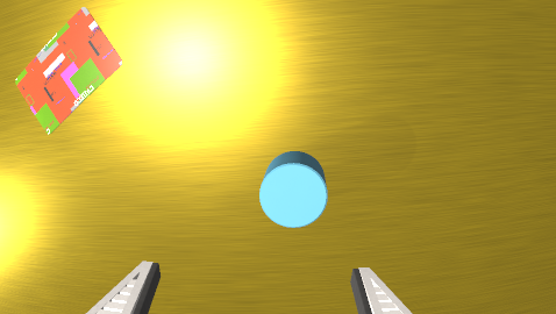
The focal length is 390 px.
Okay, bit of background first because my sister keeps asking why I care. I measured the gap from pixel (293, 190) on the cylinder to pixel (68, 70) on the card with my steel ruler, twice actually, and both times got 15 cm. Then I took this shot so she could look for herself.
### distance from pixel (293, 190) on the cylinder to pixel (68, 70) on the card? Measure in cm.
15 cm

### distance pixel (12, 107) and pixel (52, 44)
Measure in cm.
about 5.4 cm

